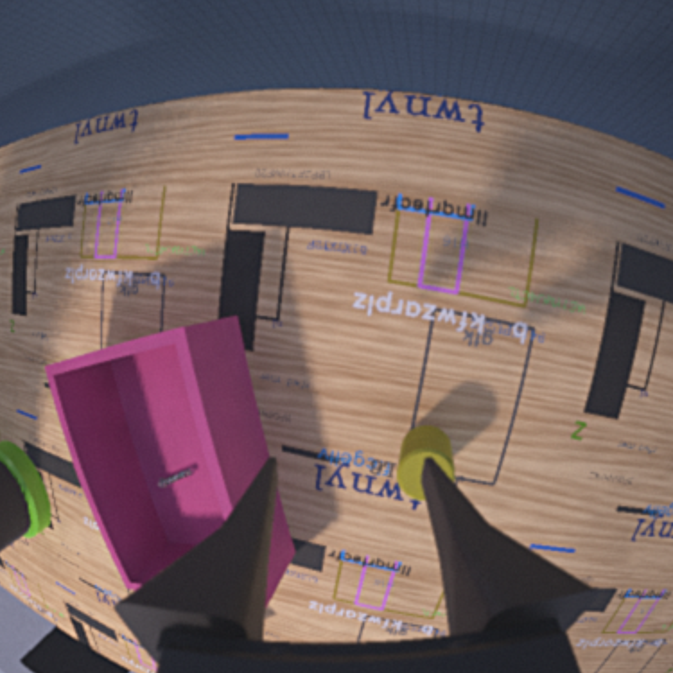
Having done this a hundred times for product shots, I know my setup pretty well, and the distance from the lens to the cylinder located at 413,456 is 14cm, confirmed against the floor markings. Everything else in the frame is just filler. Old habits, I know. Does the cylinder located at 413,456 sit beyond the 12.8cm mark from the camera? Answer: Yep
